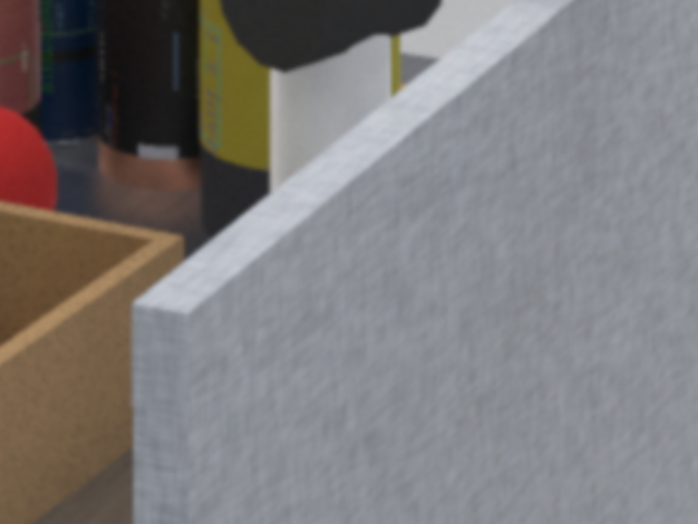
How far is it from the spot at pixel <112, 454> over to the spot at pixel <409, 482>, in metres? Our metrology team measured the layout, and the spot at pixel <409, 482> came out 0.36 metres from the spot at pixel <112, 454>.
That's given as 0.36 metres.
